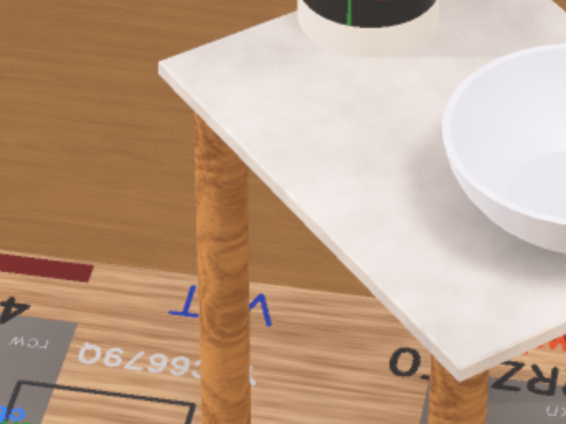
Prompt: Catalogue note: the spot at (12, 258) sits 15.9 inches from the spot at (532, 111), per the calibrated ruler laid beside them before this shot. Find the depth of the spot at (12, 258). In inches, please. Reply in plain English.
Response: Depth: 55.7 inches.

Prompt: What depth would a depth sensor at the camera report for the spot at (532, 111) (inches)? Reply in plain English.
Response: The camera is 42.9 inches from the spot at (532, 111).

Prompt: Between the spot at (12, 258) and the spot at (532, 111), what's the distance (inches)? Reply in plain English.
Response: 15.9 inches

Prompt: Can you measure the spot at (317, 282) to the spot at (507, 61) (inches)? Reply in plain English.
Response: It comes to 58 inches.

